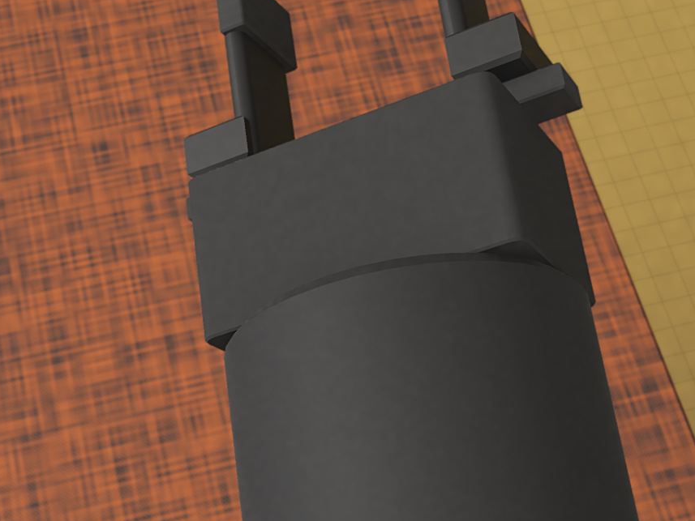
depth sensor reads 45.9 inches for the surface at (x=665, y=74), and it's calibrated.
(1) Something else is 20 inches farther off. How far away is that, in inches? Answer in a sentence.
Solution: That comes to 65.9 inches.
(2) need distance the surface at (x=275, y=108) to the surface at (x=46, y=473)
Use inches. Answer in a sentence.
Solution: The straight-line distance between the surface at (x=275, y=108) and the surface at (x=46, y=473) is 8.2 inches.
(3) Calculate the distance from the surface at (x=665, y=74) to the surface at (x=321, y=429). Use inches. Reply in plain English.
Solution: Straight-line distance, the surface at (x=665, y=74) to the surface at (x=321, y=429): 40.6 inches.
